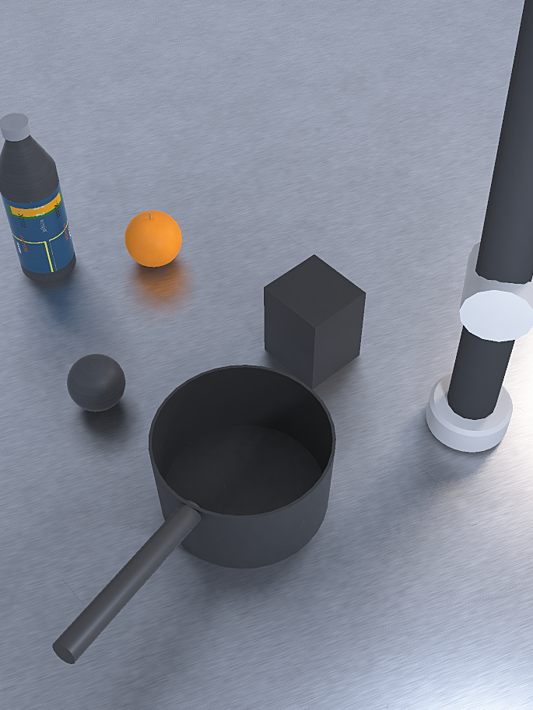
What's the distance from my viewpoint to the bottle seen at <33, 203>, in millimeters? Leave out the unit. 1054
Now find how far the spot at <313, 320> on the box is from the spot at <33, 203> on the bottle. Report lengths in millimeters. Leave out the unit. 334
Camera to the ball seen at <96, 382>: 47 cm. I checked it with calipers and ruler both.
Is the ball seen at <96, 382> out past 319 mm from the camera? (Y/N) Y
